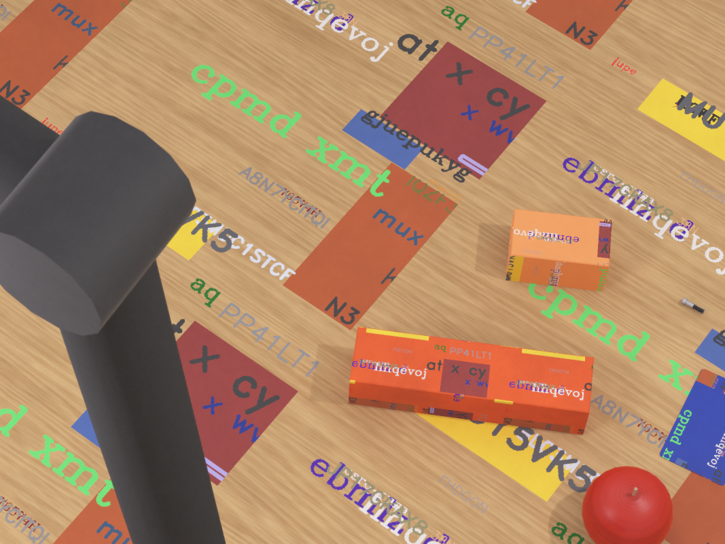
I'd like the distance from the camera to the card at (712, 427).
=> about 150.2 cm
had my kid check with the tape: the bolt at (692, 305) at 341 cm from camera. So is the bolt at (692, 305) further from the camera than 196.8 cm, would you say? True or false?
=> true
